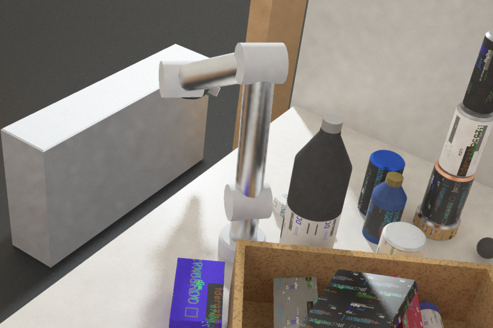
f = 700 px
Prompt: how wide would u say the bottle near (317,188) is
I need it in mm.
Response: approximately 85 millimeters

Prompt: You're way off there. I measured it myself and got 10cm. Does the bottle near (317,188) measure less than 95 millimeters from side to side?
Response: no

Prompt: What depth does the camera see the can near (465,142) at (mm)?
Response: approximately 1402 millimeters

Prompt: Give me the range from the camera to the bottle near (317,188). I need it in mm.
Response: approximately 1210 millimeters

